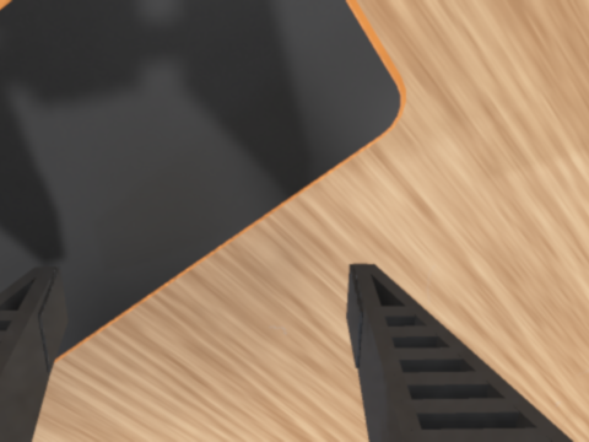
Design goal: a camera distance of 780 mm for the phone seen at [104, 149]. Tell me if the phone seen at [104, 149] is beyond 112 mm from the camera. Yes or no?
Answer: yes
